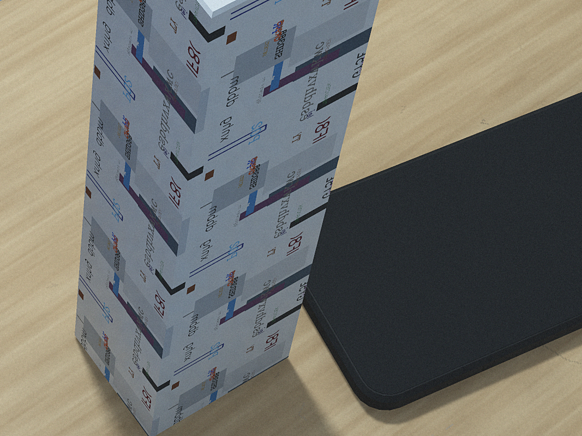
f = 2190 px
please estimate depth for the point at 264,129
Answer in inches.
20.2
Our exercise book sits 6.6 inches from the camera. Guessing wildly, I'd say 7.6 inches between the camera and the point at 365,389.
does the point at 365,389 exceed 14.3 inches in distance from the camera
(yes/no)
Yes.
